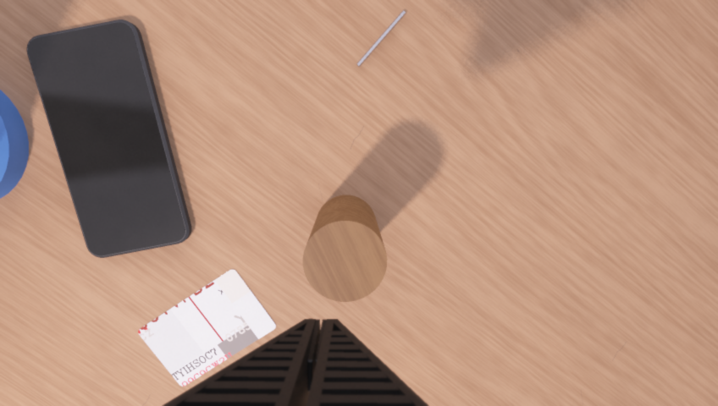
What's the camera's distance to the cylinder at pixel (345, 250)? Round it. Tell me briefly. Relative to the camera, the cylinder at pixel (345, 250) sits at a depth of 21cm.
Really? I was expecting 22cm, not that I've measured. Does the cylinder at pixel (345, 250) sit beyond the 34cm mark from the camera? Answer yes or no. no
